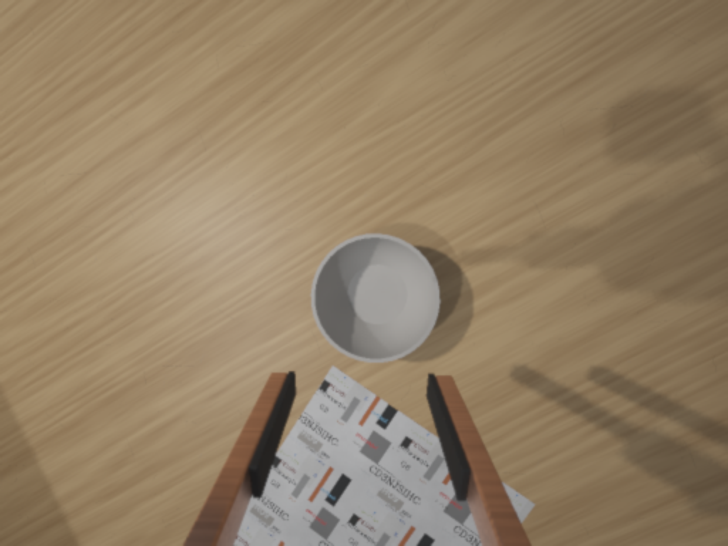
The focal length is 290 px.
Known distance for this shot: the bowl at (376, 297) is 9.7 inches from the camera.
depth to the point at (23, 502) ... 11.6 inches
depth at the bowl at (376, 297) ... 9.7 inches
